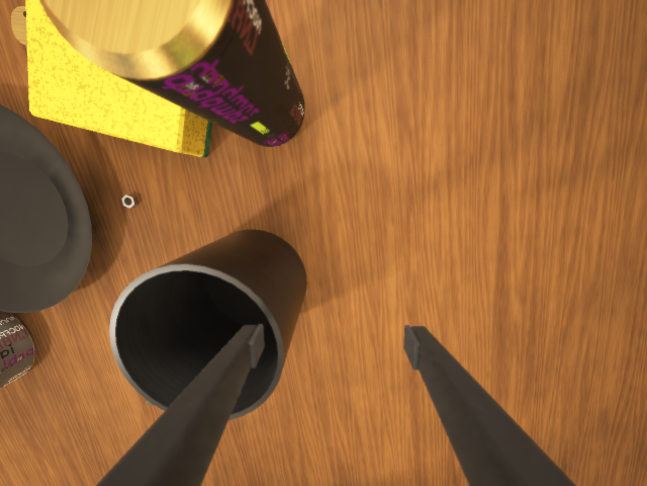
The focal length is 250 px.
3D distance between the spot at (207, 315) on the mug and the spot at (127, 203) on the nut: 4.5 inches.
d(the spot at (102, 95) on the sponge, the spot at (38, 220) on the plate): 5.5 inches.
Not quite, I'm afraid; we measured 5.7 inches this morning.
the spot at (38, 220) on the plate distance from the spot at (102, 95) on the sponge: 5.7 inches.
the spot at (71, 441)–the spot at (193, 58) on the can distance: 17 inches.
